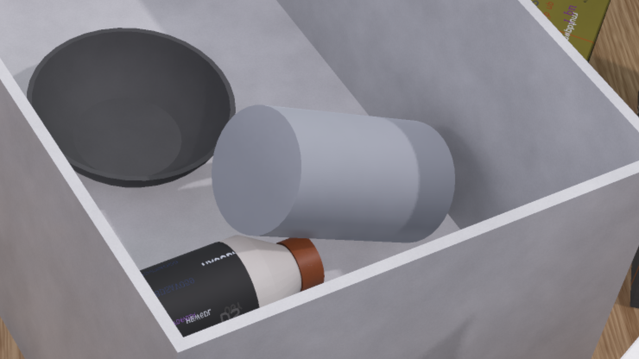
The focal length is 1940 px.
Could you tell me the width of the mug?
The mug: about 6.4 cm.
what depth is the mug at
95.7 cm, roughly.
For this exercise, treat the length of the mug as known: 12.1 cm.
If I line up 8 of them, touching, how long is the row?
That would be 96.8 cm.
